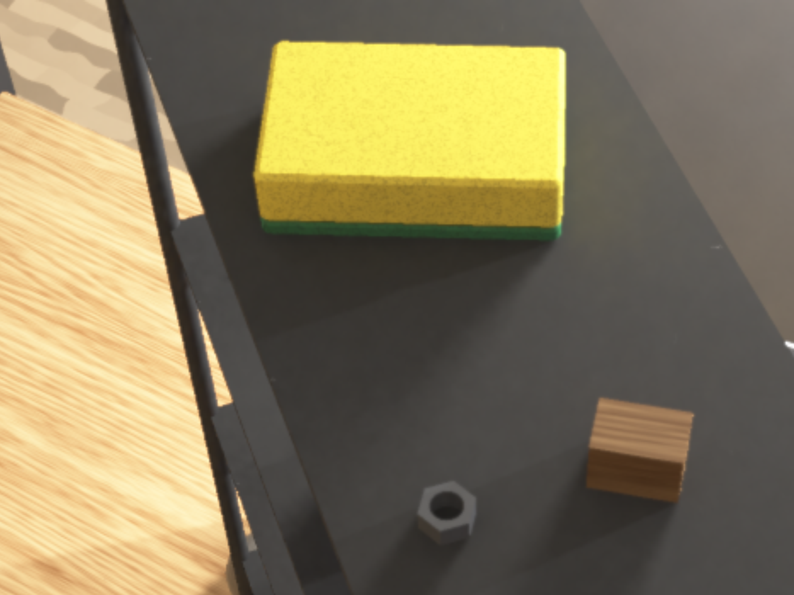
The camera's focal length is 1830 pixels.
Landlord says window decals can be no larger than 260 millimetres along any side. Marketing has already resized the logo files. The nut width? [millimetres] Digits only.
17

